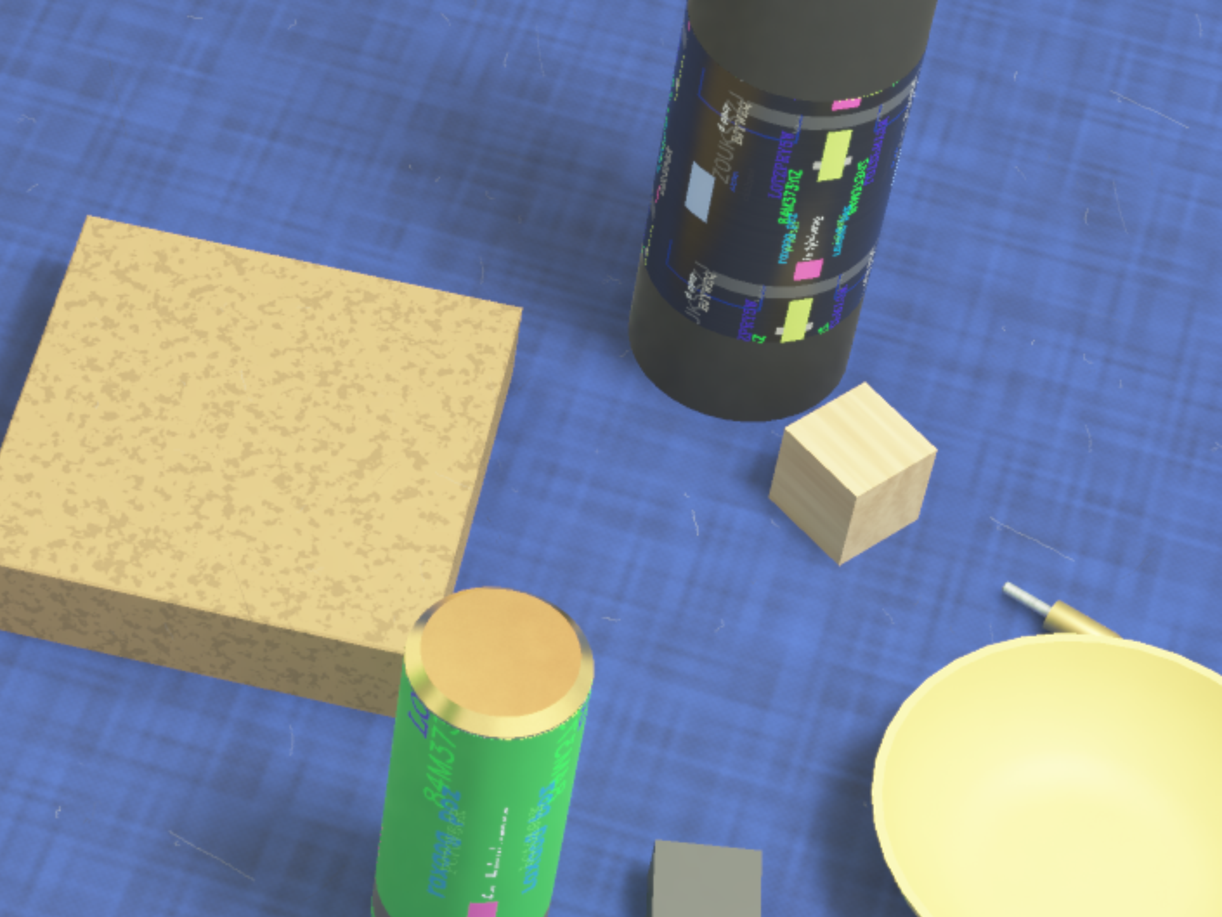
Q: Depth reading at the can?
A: The can sits about 114.4 centimetres away.
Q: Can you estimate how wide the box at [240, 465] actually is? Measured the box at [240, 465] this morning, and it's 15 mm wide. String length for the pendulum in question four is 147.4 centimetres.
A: It looks closer to 15 centimetres, so I'd double-check that 15 mm.
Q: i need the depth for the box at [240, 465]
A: 130.5 centimetres.
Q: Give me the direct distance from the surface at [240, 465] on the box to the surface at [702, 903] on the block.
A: It comes to 20.8 centimetres.
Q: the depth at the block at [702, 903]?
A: About 123.3 centimetres from the camera.
